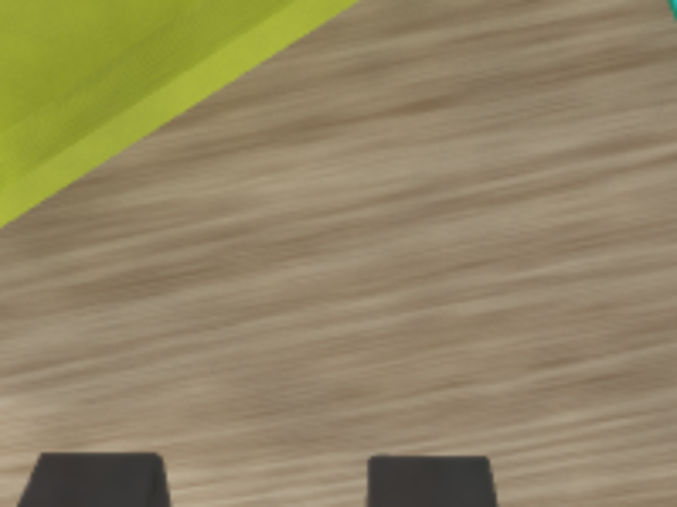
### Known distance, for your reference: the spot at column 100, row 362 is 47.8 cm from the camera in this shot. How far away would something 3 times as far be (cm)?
143.4

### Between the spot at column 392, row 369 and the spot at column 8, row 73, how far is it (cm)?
18.4

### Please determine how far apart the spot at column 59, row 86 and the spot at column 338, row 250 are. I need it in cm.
11.3

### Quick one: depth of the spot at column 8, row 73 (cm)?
39.6

